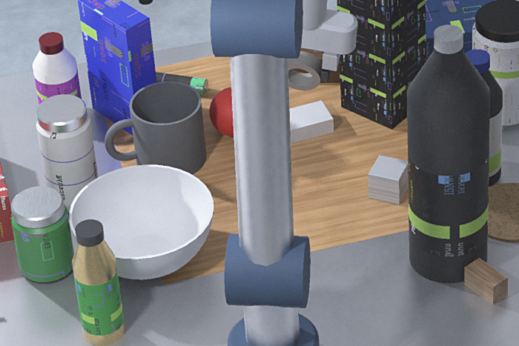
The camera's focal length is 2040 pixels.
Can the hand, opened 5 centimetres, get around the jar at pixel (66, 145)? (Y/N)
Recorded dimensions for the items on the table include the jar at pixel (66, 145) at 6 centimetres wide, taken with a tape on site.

N

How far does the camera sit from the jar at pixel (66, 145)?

230 centimetres

